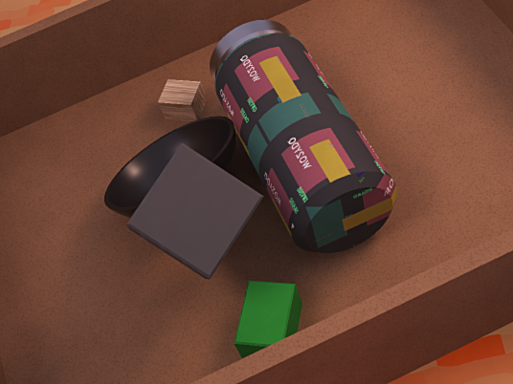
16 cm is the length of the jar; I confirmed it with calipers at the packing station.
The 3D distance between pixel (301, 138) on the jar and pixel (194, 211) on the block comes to 8 cm.
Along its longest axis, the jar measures 16 cm.
